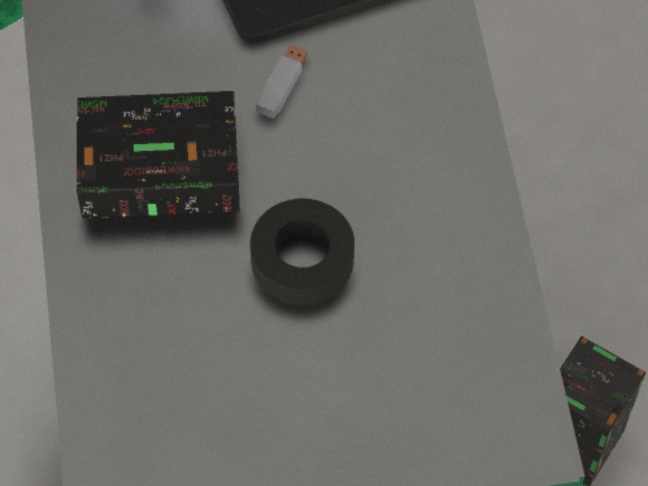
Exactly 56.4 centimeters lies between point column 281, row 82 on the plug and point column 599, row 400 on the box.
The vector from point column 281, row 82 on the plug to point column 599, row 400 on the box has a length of 56.4 centimeters.
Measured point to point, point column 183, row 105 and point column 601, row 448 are 64.6 centimeters apart.
